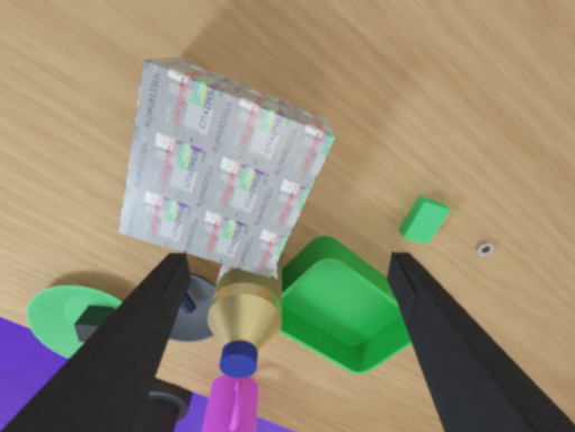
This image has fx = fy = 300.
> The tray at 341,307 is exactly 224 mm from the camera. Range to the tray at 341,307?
224 mm.
